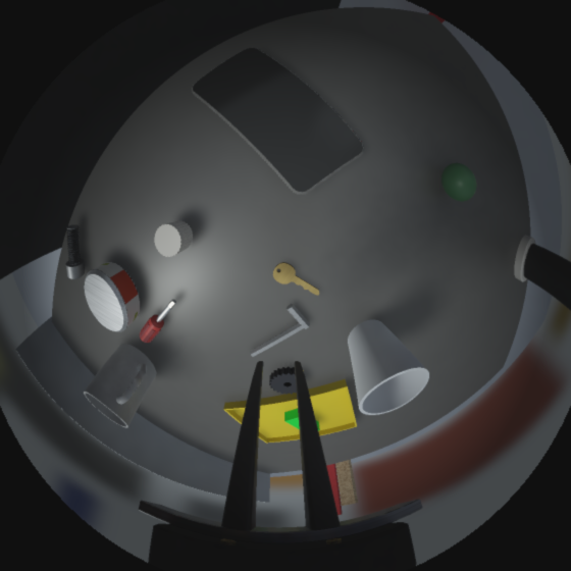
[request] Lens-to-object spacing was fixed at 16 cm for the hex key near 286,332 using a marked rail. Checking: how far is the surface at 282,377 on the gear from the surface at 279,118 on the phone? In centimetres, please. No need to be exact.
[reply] 22 cm.
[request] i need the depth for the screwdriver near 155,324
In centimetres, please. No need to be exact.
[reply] 15 cm.
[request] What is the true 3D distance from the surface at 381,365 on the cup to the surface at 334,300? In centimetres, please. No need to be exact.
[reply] 6 cm.
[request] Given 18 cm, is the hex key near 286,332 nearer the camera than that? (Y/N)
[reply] Y.
